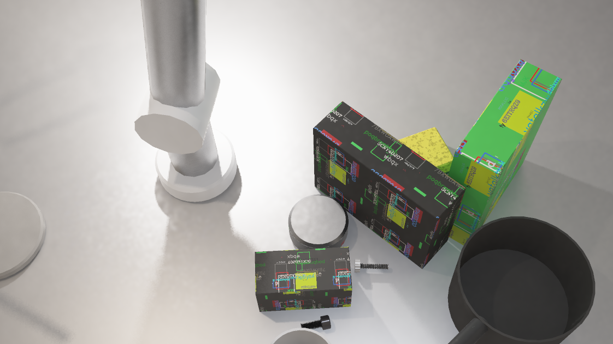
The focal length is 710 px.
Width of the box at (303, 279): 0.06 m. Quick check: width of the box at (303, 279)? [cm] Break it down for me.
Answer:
True size ≈ 6.0 cm (given)
So the width is 6.0 cm.
